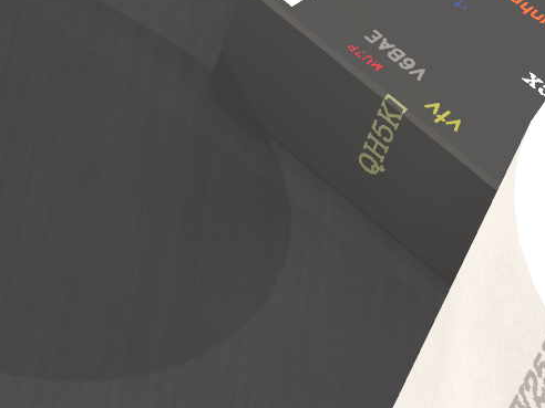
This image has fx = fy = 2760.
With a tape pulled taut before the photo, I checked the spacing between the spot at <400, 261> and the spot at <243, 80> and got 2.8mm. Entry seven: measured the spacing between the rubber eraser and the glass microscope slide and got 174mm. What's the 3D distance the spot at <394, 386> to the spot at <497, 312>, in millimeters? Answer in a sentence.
It comes to 96mm.
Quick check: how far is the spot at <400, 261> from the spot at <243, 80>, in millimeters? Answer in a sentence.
2.8mm can't be right. It looks like about 40mm.
